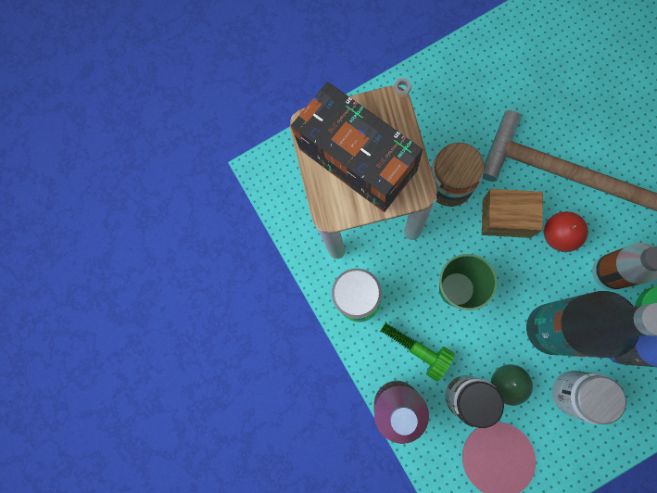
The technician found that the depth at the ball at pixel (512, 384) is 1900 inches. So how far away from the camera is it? It looks closer to 28.6 inches, so I'd double-check that 1900 inches.
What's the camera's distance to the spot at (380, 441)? 58.9 inches.
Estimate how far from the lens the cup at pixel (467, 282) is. 31.8 inches.
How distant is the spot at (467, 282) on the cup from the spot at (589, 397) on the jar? 8.9 inches.
